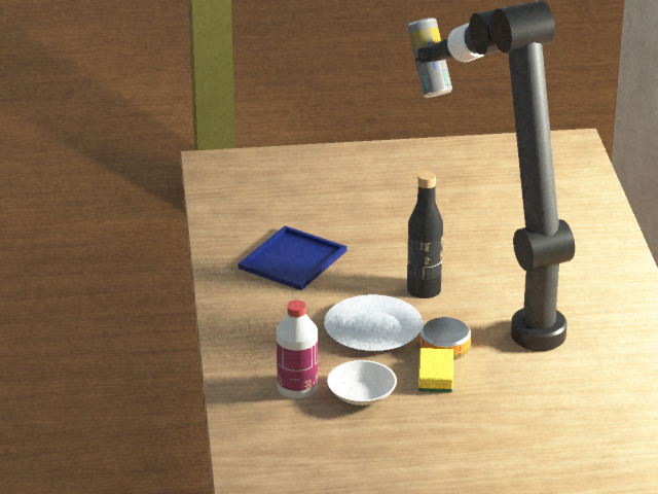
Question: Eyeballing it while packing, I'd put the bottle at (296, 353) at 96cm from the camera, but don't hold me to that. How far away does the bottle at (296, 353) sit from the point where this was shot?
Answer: I'd estimate 338cm.

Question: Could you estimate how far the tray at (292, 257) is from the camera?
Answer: 378cm or so.

